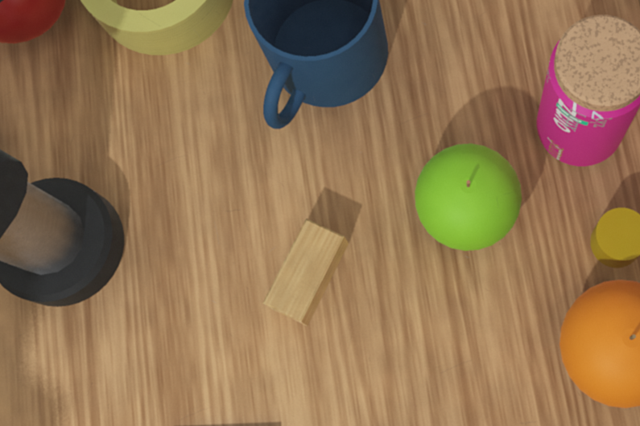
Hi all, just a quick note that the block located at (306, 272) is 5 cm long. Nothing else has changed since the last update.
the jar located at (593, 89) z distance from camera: 49 cm.
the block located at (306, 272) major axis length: 5 cm.
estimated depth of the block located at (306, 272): 56 cm.
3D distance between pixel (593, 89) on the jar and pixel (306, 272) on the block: 18 cm.
